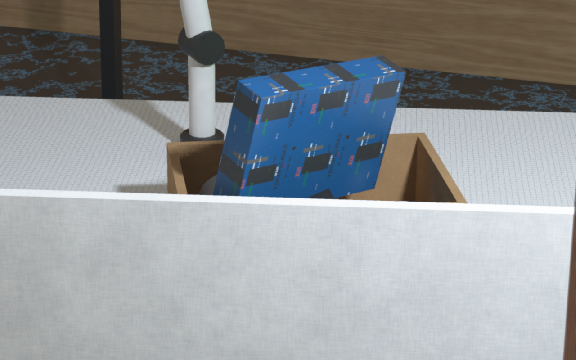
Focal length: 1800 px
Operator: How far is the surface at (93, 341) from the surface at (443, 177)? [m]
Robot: 0.72
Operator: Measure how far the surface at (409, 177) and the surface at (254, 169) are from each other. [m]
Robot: 0.39
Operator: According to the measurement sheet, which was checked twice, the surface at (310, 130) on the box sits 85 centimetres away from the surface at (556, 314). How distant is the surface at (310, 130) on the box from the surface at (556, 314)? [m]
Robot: 0.85
